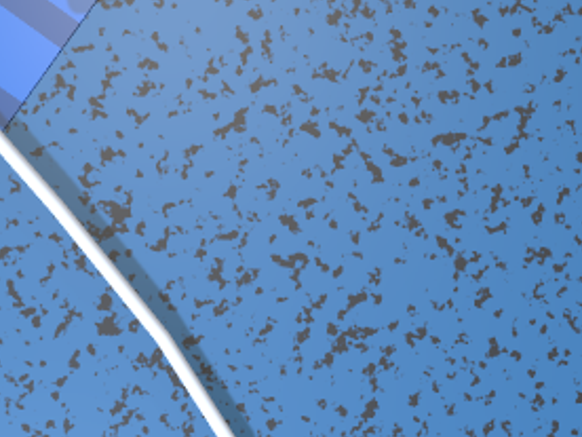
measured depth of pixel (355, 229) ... 8.2 in
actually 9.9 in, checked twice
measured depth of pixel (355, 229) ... 9.9 in
